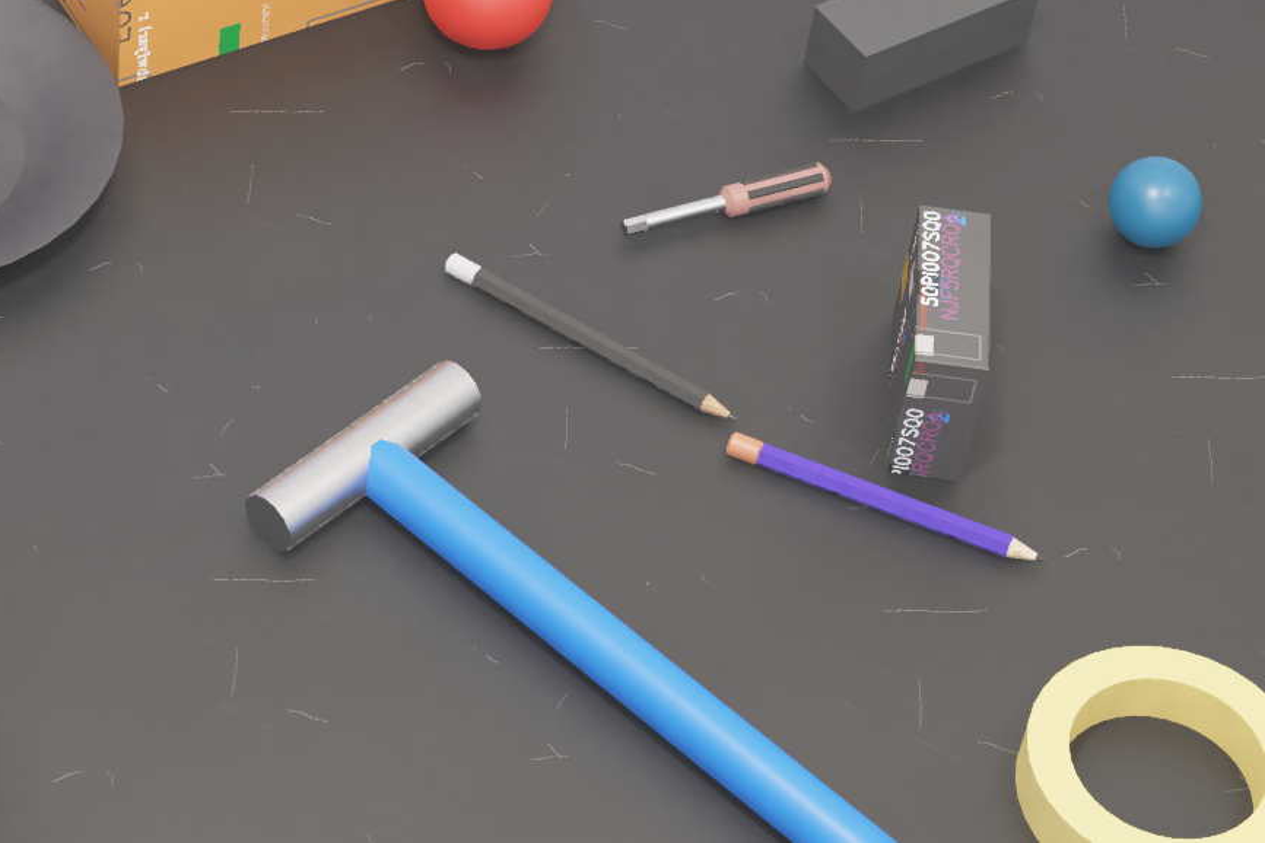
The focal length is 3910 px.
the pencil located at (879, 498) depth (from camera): 5.2 feet
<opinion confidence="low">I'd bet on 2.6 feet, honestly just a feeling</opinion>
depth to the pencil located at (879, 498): 5.2 feet
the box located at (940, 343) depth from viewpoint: 5.2 feet
